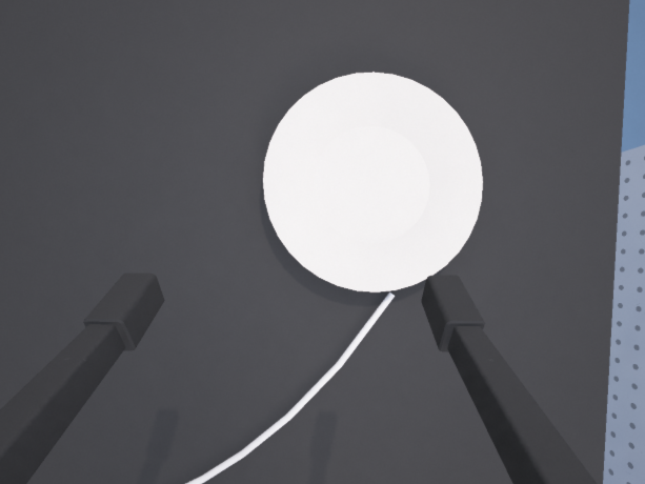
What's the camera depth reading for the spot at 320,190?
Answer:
0.216 metres
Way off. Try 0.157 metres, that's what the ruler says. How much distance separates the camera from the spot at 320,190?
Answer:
0.157 metres
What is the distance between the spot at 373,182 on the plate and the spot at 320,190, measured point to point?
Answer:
0.026 metres
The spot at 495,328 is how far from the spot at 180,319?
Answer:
0.156 metres
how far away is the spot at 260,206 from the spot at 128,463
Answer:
0.136 metres
